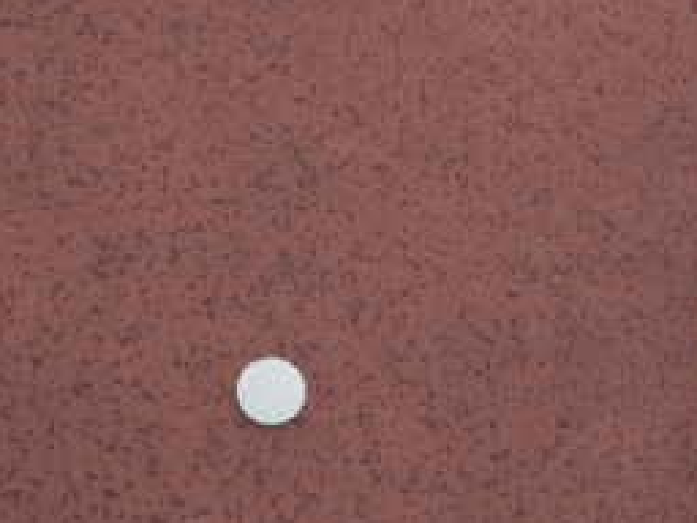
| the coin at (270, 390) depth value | 23.6 cm |
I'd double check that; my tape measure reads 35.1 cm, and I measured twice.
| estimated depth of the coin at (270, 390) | 35.1 cm |
